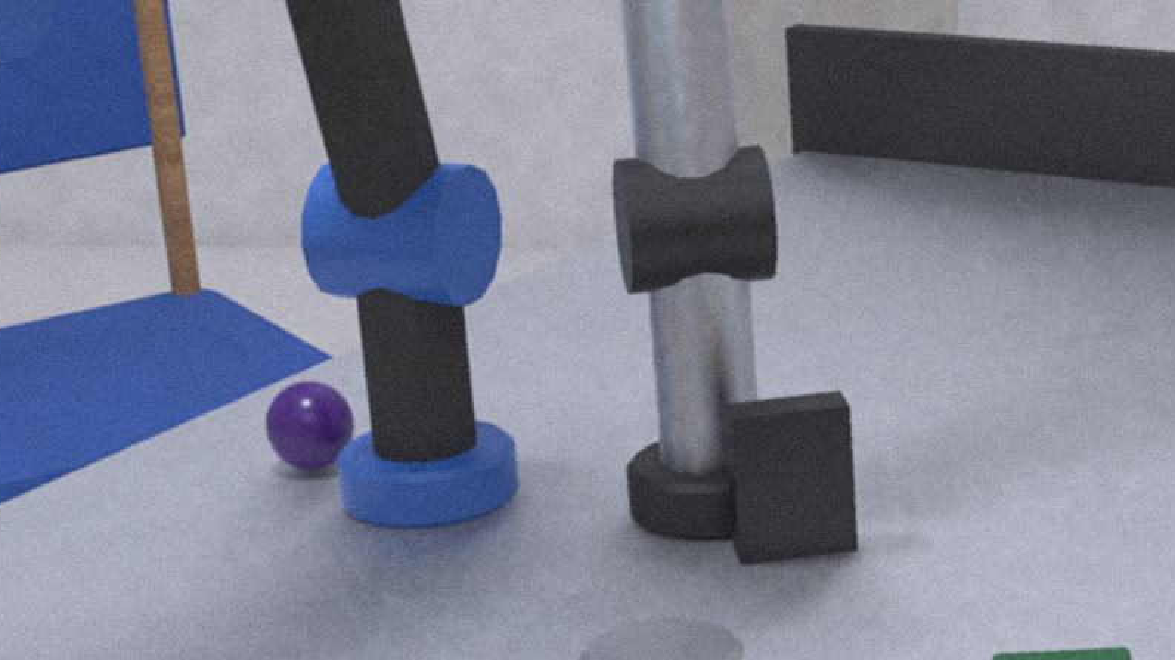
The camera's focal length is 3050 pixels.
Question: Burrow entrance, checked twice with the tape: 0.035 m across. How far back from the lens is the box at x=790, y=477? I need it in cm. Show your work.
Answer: True span ≈ 7.3 cm
Edges: (728, 482), (854, 473)
Span in pixels = √((854 - 728)² + (482 - 473)²) = 126 px
Depth = focal length · true span / span in pixels = 3050 · 7.3 / 126 = 176.7 cm
